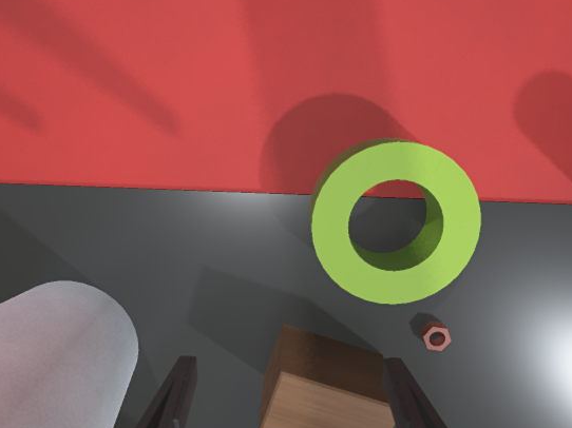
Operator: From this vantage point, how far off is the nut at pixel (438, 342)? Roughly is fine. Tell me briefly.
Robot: The depth of the nut at pixel (438, 342) is 18 cm.
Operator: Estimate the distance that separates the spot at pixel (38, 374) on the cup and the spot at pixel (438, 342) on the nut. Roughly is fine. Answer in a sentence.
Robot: In the real scene, the spot at pixel (38, 374) on the cup and the spot at pixel (438, 342) on the nut are separated by 14 cm, point to point.
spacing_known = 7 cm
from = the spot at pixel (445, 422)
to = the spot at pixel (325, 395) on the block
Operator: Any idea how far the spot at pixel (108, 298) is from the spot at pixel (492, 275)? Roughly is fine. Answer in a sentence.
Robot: A string stretched from the spot at pixel (108, 298) to the spot at pixel (492, 275) would measure 14 cm.
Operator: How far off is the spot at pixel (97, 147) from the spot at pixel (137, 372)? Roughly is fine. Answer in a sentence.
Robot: In the real scene, the spot at pixel (137, 372) and the spot at pixel (97, 147) are separated by 9 cm, point to point.
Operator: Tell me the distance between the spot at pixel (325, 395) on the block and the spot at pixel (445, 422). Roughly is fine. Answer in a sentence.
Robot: Between the spot at pixel (325, 395) on the block and the spot at pixel (445, 422), the distance is 7 cm.
